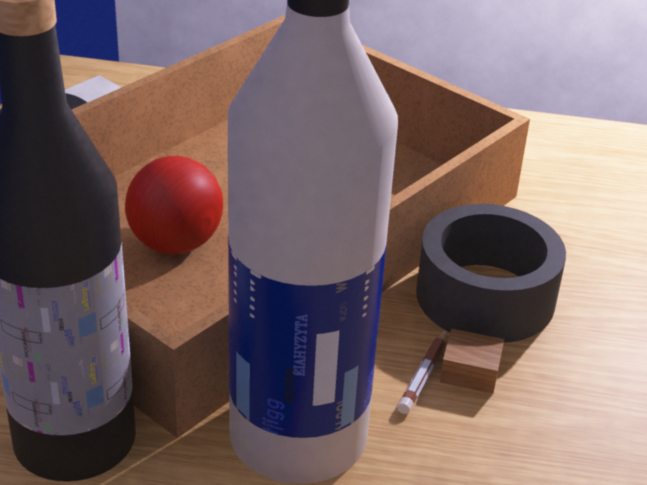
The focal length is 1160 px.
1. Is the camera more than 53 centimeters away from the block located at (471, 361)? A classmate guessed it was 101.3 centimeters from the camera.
Yes
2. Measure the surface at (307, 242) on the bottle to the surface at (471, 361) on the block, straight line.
21.8 centimeters
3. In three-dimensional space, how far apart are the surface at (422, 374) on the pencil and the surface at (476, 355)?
3.9 centimeters
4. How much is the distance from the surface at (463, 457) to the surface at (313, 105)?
27.7 centimeters
